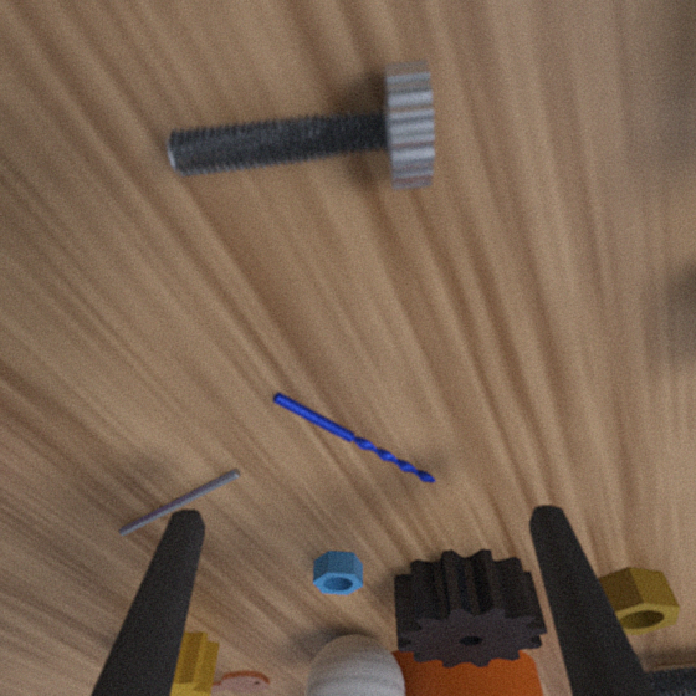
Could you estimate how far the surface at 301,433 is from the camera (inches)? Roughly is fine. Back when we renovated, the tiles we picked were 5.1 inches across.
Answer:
6
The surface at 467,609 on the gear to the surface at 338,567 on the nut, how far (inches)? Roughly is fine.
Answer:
2
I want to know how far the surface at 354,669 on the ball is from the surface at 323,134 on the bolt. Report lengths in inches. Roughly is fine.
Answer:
8
